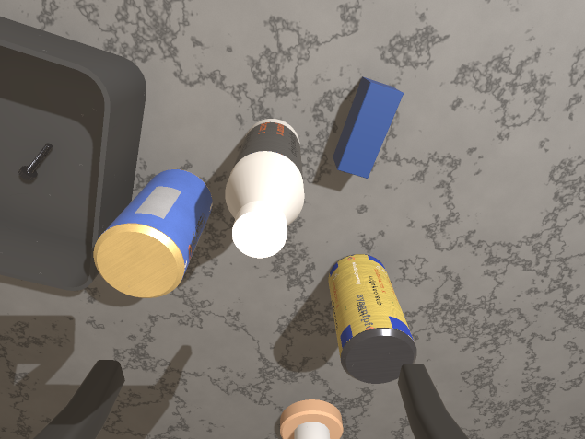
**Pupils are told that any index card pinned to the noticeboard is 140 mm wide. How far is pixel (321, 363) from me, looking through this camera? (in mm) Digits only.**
492

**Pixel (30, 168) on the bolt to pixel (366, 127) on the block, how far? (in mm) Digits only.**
313

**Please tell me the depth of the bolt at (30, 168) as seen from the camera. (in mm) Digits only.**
352

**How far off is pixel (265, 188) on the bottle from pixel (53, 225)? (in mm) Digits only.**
290

